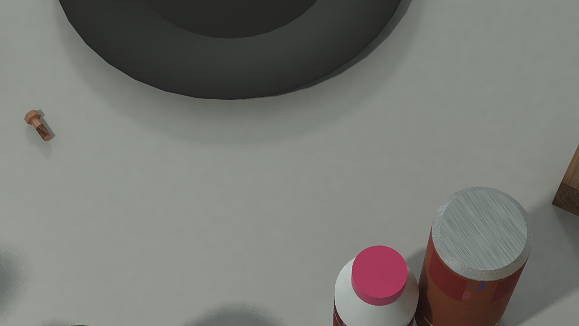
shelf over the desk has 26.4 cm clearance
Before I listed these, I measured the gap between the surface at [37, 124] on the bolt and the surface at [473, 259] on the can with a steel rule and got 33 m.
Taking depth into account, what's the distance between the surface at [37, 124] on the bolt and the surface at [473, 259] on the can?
It looks closer to 32.8 cm, so I'd double-check that 33 m.
